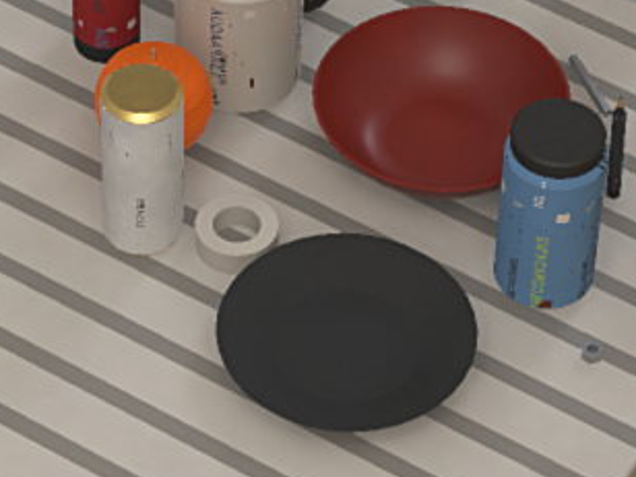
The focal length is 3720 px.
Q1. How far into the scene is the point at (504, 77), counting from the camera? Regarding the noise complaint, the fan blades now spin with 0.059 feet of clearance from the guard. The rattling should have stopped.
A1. Around 8.4 feet.

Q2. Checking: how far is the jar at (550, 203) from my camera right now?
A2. Around 7.7 feet.

